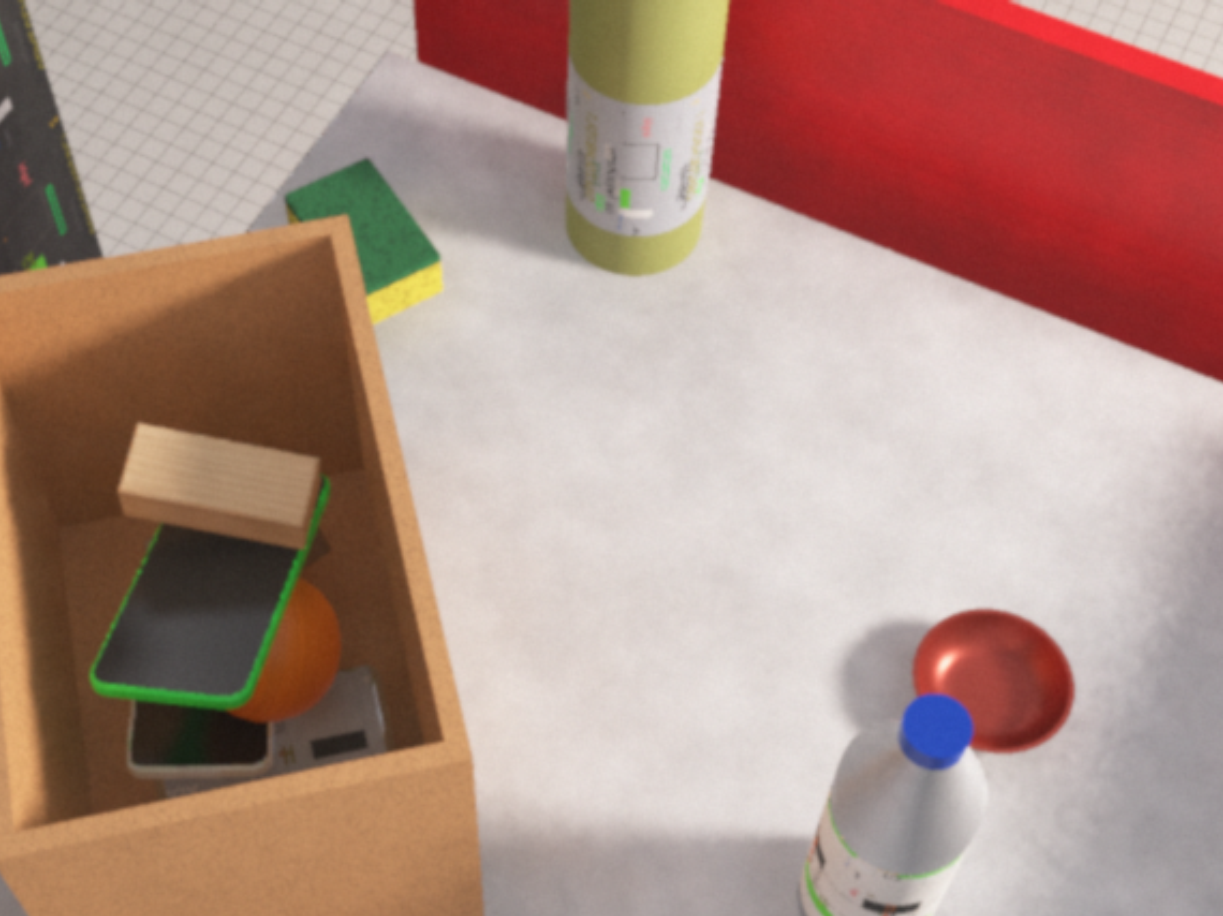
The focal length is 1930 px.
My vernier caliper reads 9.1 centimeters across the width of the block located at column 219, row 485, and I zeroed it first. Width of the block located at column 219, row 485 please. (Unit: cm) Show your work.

True size ≈ 9.1 cm, as given
So the width is 9.1 cm.
